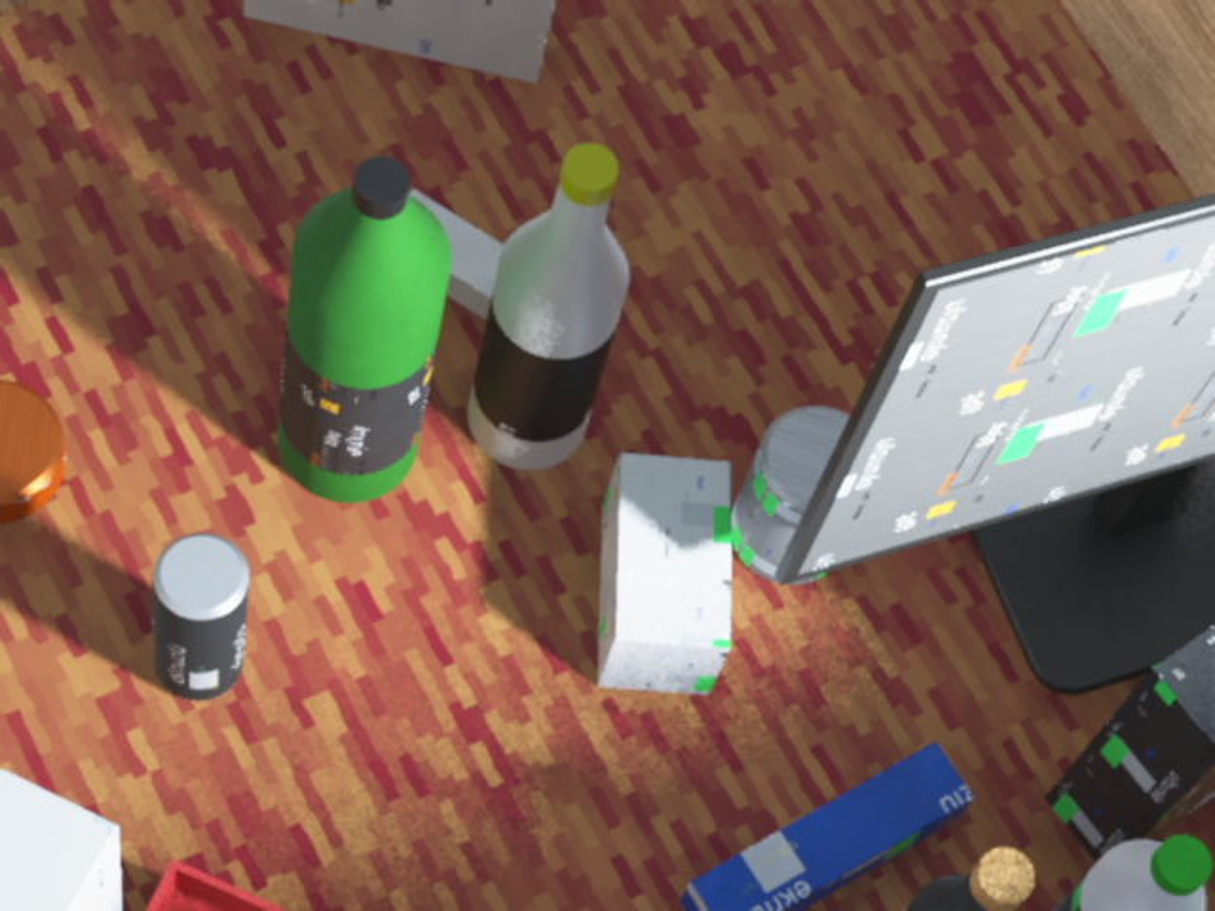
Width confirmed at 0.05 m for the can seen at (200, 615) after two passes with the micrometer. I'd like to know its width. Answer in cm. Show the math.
Real span ≈ 5.0 cm, as given
No estimate is needed, so the answer is 5.0 cm.
